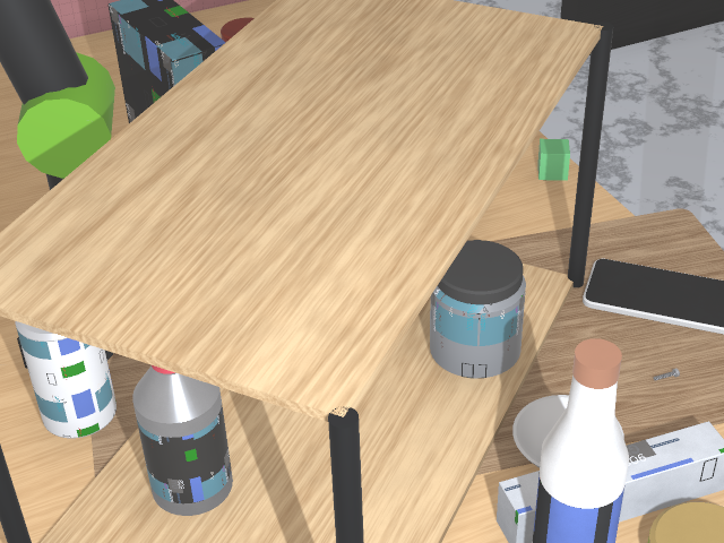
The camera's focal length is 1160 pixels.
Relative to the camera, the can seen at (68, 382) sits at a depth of 973 millimeters.
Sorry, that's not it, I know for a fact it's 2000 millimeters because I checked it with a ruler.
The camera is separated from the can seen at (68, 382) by 2000 millimeters.
